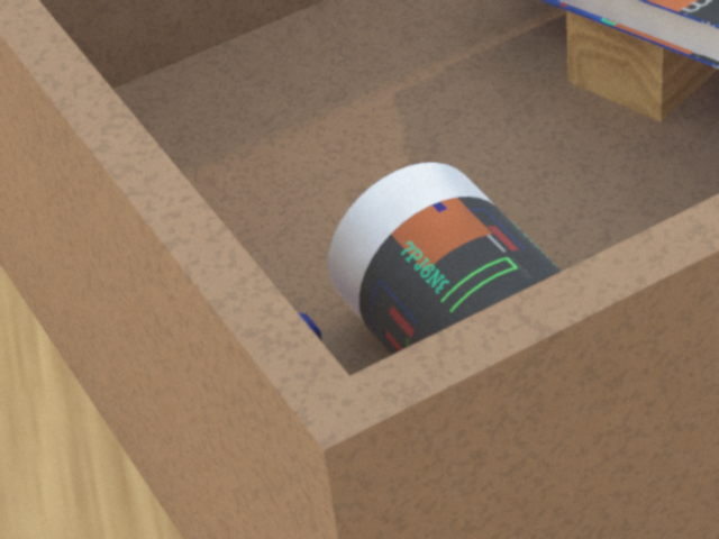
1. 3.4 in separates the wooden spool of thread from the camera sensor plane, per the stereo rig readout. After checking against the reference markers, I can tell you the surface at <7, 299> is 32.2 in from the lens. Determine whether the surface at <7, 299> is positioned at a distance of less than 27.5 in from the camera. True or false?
False
